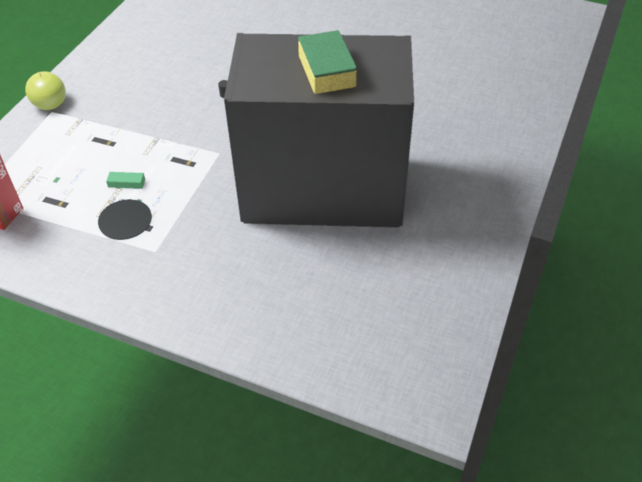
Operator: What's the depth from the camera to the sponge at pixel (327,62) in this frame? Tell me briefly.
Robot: About 1.2 m from the camera.
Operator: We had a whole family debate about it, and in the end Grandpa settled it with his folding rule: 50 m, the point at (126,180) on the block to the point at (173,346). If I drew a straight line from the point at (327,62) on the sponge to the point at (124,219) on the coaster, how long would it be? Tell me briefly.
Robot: Estimated: 0.5 m.
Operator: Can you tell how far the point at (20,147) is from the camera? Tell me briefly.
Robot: Approximately 1.6 m.
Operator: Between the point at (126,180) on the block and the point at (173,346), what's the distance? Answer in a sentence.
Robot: It looks closer to 0.4 m, so I'd double-check that 50 m.
